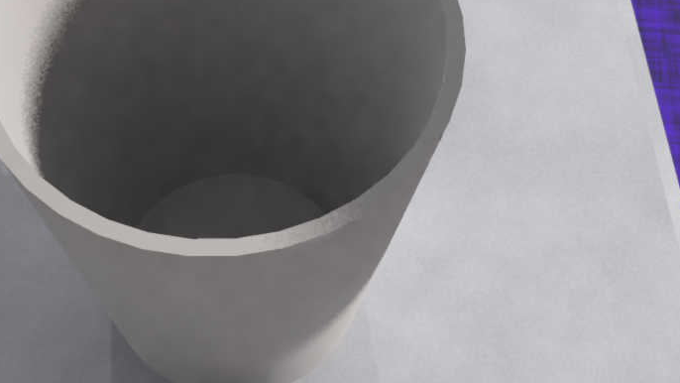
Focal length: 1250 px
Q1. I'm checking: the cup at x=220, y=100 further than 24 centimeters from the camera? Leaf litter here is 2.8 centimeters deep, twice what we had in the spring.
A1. Yes

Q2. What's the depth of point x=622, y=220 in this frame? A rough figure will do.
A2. Approx. 31 centimeters

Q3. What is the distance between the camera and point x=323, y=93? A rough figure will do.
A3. Approx. 27 centimeters

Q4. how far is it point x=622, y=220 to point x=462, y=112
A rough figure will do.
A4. Approx. 5 centimeters

